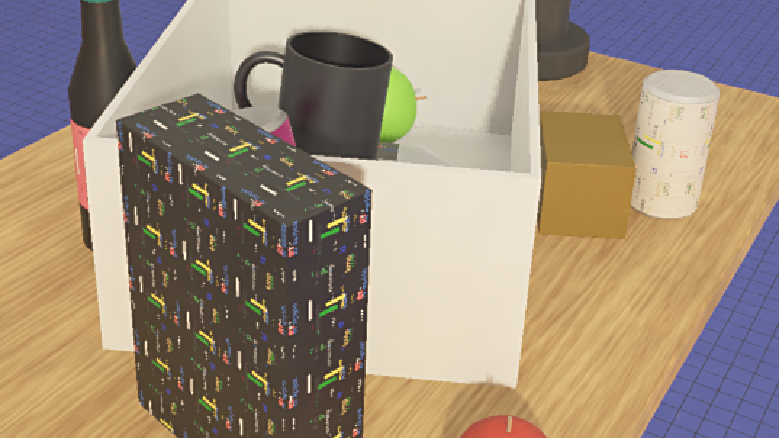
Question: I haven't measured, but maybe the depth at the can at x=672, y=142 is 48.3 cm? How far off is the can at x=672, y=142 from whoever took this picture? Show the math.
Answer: True span ~ 6.2 cm
Edges: (635, 138), (706, 150)
Span in pixels = sqrt((706 - 635)**2 + (150 - 138)**2) = 72 px
Focal length ~ 1140 px
Depth = focal length * true span / span in pixels = 1140 * 6.2 / 72 = 98.2 cm
